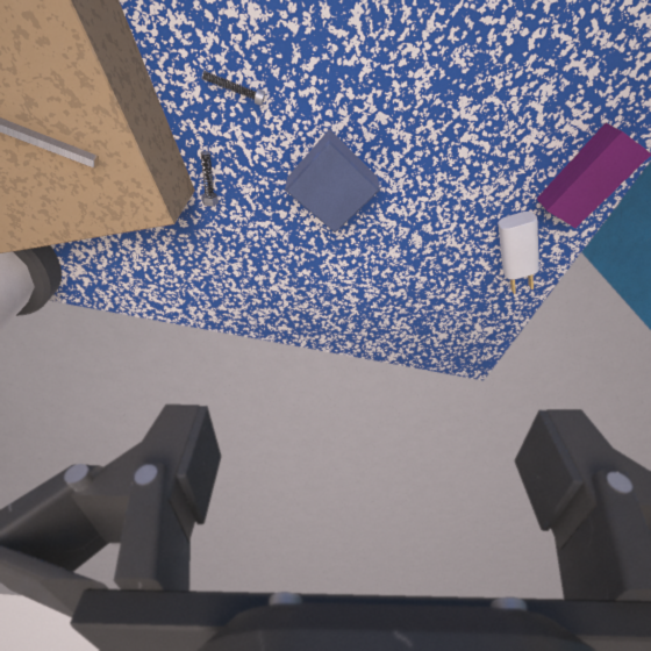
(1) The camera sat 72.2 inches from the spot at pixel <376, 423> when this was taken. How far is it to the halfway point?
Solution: 36.1 inches.
